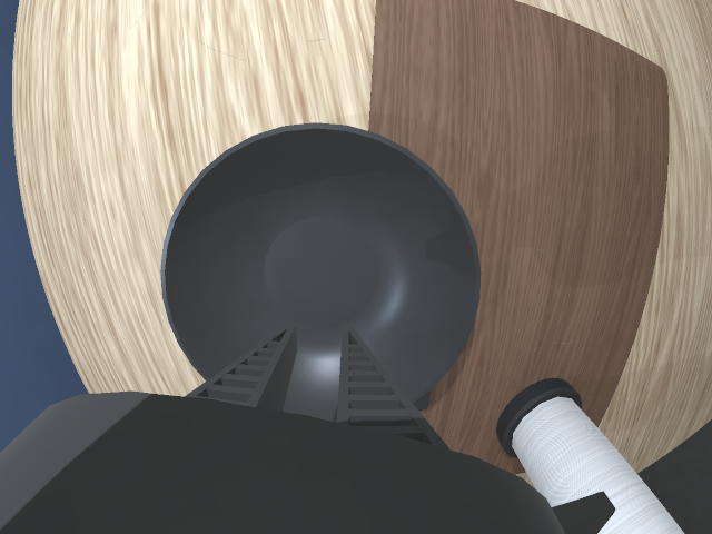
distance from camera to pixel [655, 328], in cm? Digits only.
26.4

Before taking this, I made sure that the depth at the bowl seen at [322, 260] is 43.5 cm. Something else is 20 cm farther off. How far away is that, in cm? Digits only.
63.5

